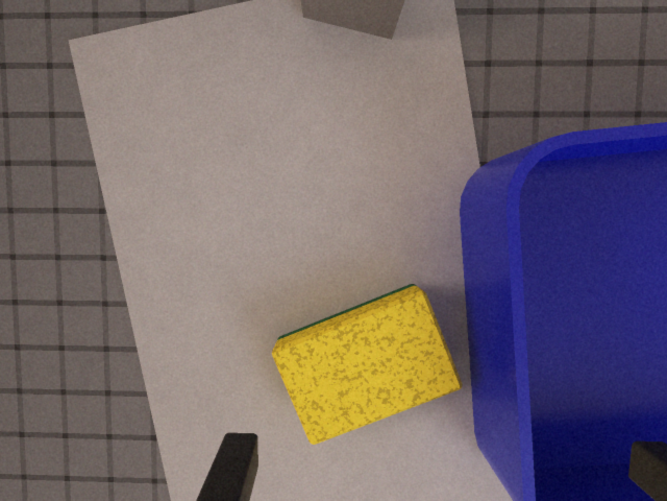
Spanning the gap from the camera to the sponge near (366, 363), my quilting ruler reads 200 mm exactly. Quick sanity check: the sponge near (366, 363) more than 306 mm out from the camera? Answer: Nope.
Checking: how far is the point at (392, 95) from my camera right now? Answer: ~215 mm.
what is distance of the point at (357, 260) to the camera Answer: ~221 mm.
